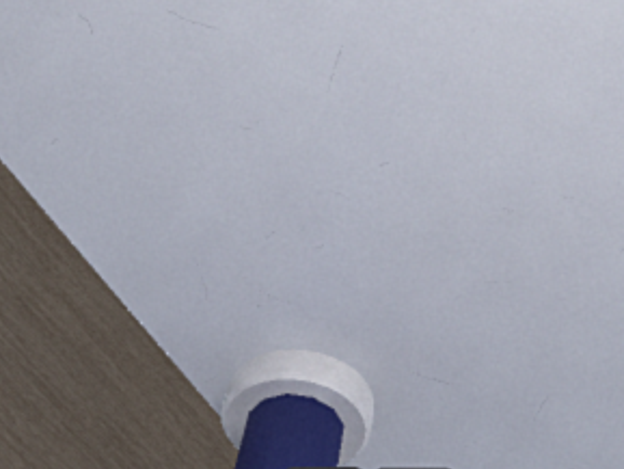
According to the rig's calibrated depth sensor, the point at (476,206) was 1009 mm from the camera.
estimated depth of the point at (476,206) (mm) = 1009
